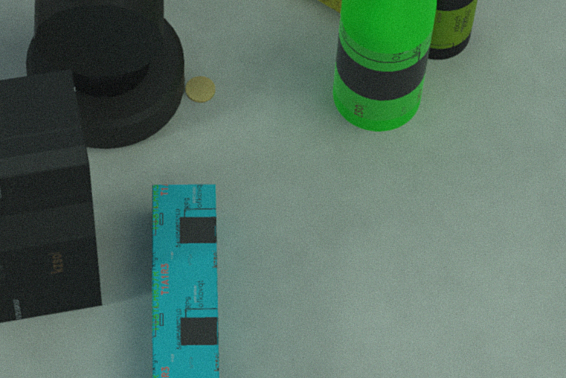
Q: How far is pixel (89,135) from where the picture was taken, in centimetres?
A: Its depth is about 146 centimetres.
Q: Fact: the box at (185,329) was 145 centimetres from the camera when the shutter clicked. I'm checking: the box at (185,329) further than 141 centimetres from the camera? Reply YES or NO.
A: YES.
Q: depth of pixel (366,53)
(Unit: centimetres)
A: The camera is 150 centimetres from pixel (366,53).
